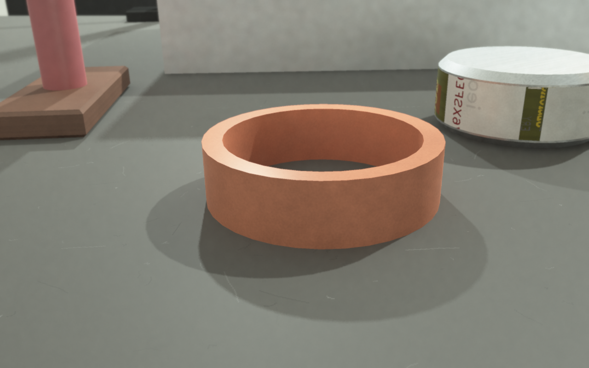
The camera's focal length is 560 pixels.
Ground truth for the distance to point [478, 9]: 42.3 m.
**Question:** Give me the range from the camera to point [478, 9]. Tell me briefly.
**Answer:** About 42.3 cm, going by the photo. Is 42.3 m a typo?

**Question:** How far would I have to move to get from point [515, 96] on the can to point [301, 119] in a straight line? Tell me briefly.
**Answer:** Around 9.8 cm.

